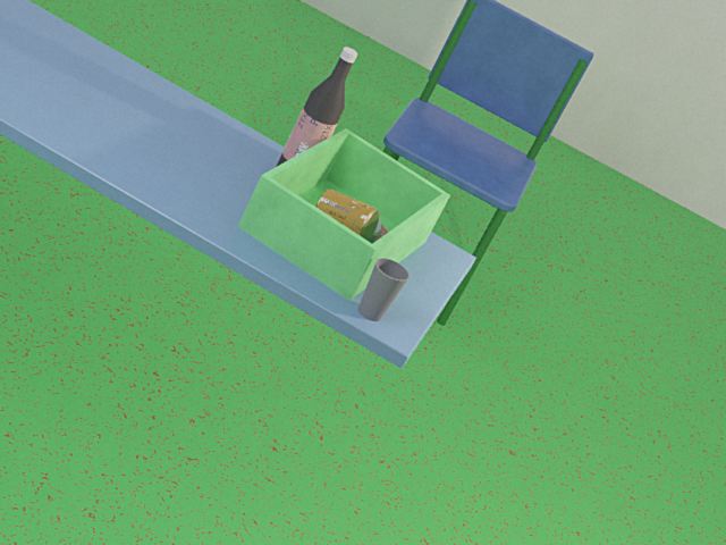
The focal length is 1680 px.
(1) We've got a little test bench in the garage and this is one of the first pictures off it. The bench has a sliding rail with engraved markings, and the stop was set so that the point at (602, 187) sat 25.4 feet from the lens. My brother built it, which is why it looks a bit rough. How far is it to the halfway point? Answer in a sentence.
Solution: That comes to 12.7 feet.
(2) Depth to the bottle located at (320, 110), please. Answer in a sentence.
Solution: The depth is 13.1 feet.
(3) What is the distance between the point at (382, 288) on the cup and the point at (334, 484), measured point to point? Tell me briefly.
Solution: Straight line: 4.9 feet.
